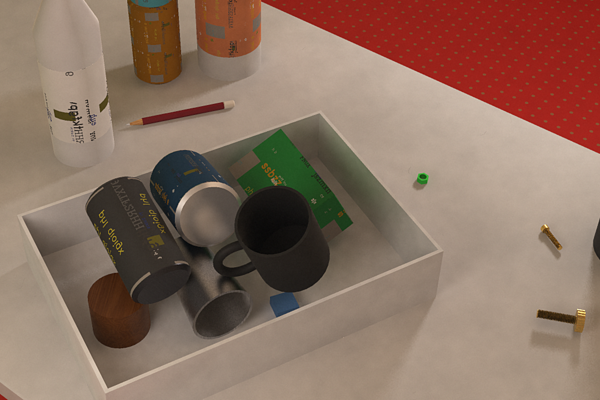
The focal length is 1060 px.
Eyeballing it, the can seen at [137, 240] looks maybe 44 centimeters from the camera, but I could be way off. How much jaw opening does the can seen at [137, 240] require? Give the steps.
Depth ≈ 107.5 cm
Opposite edges: (109, 254), (165, 224)
Size in the image = √((165 − 109)² + (254 − 224)²) = 64 px
Physical size = depth × size in the image ÷ focal length = 107.5 × 64 ÷ 1060 = 6.5 cm
